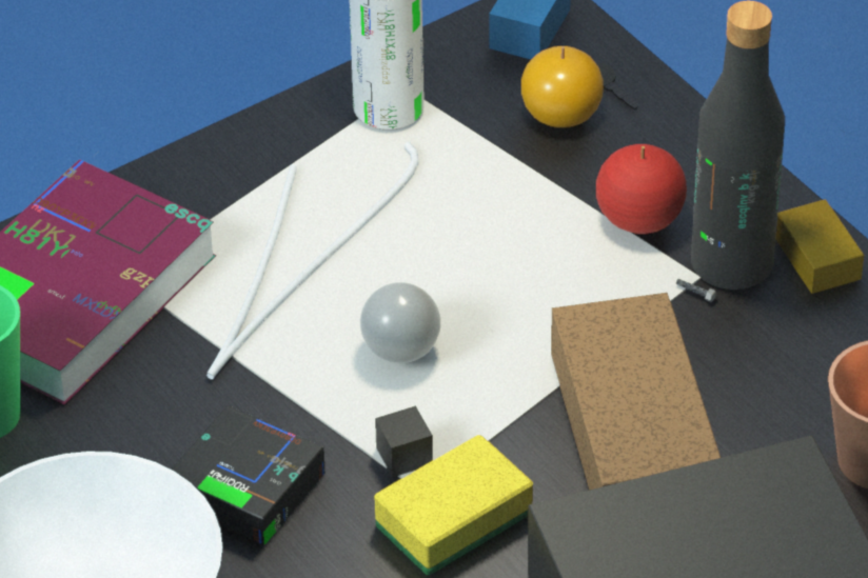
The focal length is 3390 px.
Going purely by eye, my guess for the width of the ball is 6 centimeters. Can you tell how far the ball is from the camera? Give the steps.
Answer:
True size ≈ 5.6 cm
Edges: (371, 294), (428, 351)
Size in pixels = √((428 - 371)² + (351 - 294)²) = 81 px
Distance from the camera = focal length × true size / size in pixels = 3390 × 5.6 / 81 = 234.4 cm
